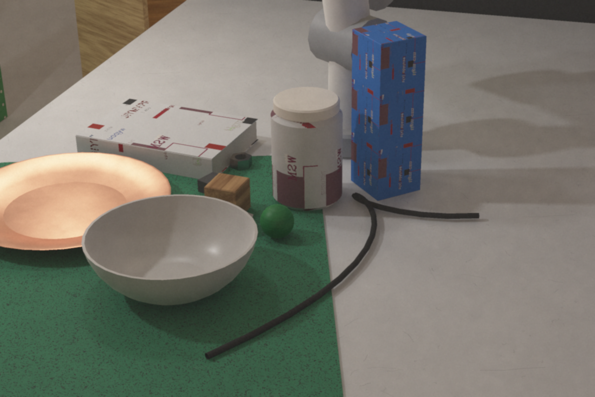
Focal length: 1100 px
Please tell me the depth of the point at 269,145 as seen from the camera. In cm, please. roughly 152.5 centimetres
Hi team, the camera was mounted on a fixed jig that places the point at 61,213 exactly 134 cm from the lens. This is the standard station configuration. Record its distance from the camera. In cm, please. 134 centimetres
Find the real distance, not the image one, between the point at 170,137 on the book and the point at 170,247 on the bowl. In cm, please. roughly 26.4 centimetres
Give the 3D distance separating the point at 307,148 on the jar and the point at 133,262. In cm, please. roughly 24.6 centimetres
